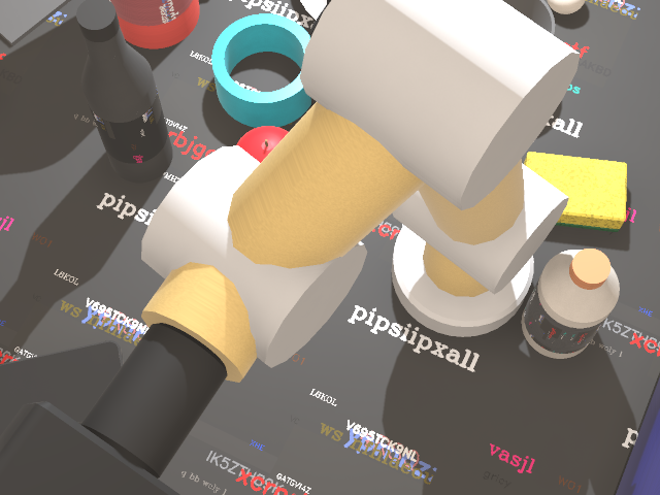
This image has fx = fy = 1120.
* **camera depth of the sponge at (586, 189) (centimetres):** 102.3
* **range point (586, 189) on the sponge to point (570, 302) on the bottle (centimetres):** 16.9
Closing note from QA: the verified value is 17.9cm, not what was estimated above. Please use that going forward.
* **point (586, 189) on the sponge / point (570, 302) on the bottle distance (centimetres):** 17.9
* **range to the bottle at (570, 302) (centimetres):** 94.7
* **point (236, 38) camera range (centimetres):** 113.6
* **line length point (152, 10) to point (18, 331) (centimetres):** 34.4
